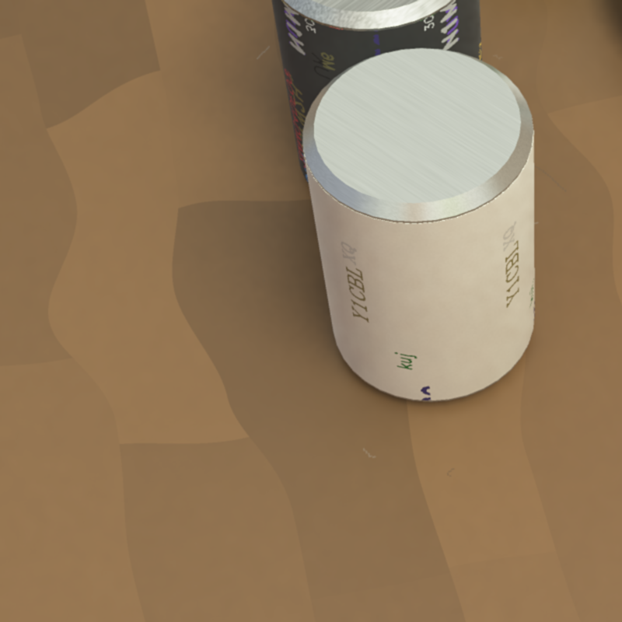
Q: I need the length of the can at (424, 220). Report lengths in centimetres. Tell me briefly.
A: 12.6 centimeters.
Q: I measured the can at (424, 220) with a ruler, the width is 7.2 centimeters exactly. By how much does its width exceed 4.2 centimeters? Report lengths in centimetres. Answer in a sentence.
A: That comes to 3 centimeters.
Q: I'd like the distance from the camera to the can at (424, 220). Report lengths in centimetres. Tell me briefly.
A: 53.5 centimeters from the camera.
